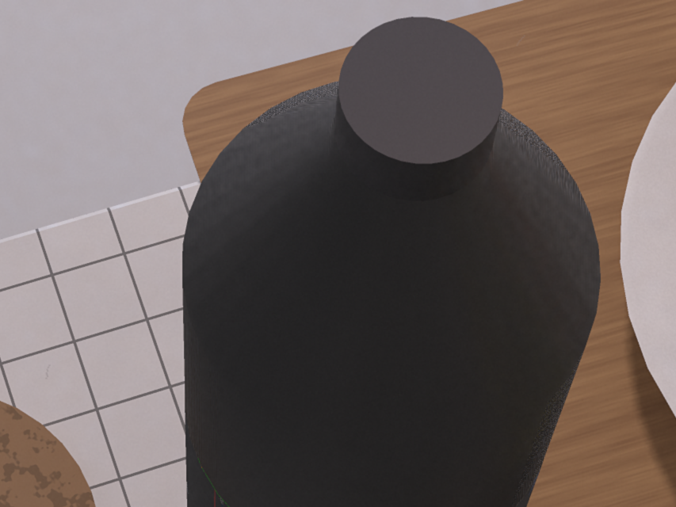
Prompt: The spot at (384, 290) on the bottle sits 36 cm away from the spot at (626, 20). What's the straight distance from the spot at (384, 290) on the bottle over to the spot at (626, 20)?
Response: I get 36 cm.

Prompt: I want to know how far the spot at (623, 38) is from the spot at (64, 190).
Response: 73.6 cm

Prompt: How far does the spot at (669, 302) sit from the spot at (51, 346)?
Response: It comes to 18.9 cm.

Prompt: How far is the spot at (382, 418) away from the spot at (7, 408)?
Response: It comes to 27.4 cm.

